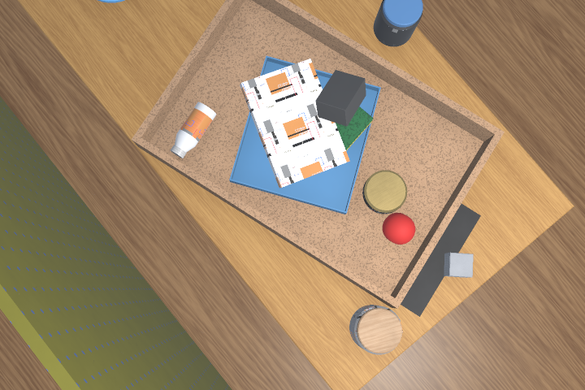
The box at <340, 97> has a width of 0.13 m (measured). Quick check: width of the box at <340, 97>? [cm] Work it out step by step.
Real span = 13.0 cm (as stated)
There's nothing to calculate: the width is 13.0 cm.
